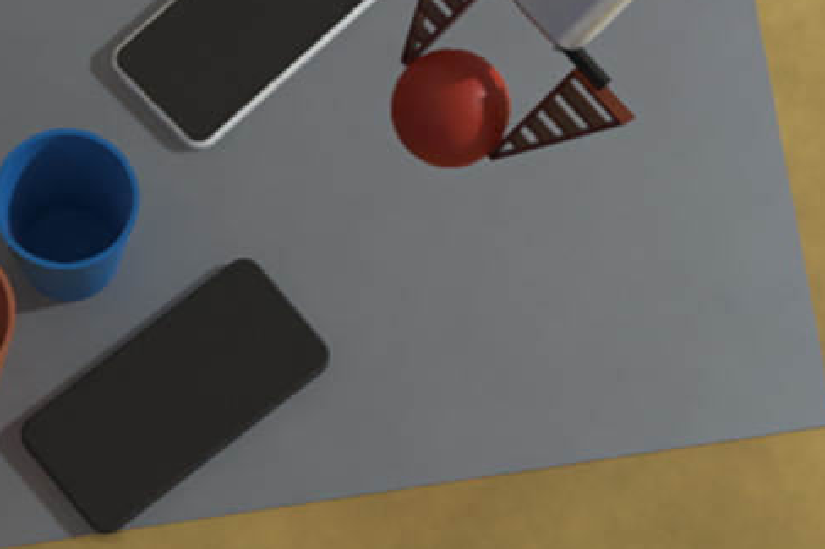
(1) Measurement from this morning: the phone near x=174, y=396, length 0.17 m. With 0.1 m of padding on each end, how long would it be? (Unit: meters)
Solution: 0.37
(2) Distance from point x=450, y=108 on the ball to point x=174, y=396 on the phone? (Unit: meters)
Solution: 0.39
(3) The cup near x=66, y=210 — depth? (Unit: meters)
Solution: 4.05
